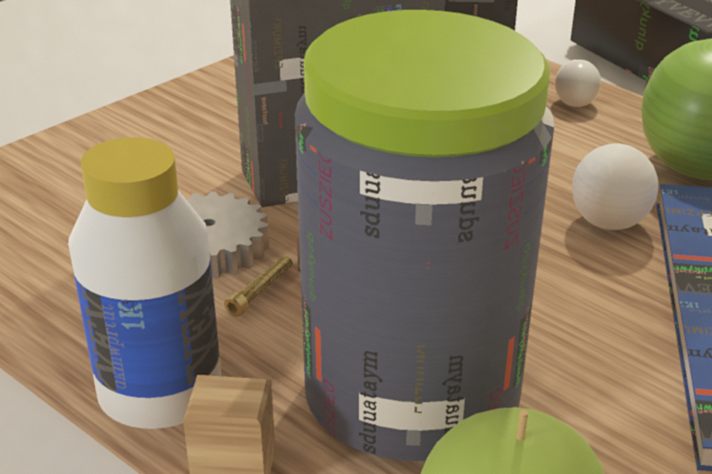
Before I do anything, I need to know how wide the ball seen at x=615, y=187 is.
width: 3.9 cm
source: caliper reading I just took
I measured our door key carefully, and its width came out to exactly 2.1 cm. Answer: 3.9 cm
